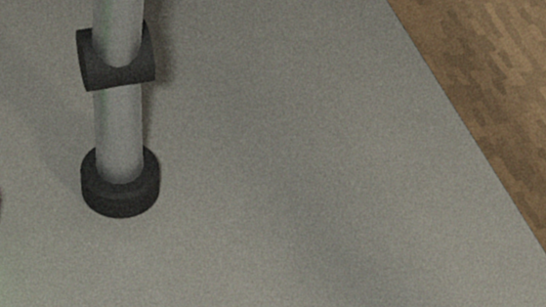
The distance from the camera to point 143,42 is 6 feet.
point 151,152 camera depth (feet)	6
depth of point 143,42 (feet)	6
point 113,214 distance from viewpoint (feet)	6
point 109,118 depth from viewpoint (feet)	6
